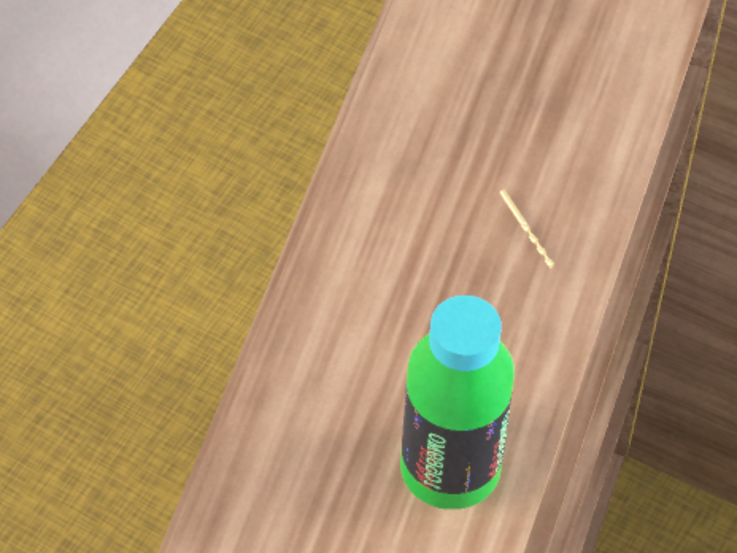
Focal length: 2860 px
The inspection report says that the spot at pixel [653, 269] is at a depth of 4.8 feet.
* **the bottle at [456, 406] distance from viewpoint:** 3.4 feet
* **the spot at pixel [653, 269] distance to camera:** 4.8 feet
